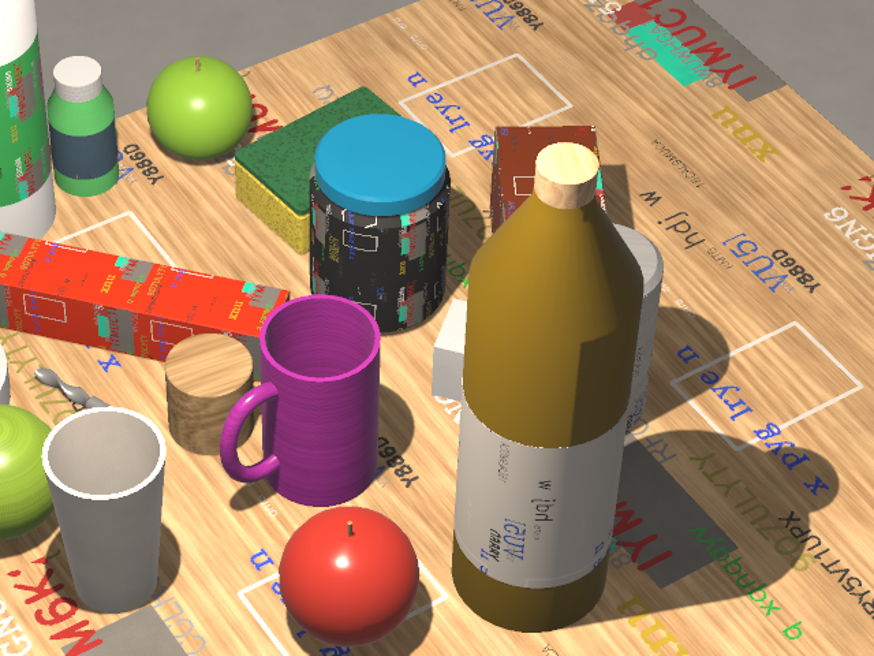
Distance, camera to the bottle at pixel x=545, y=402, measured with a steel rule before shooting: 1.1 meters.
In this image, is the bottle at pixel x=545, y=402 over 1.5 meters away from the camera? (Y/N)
N

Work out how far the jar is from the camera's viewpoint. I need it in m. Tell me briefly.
The jar has a depth from the camera of 1.3 meters.

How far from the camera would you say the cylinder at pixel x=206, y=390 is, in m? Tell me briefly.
Relative to the camera, the cylinder at pixel x=206, y=390 sits at a depth of 1.3 meters.

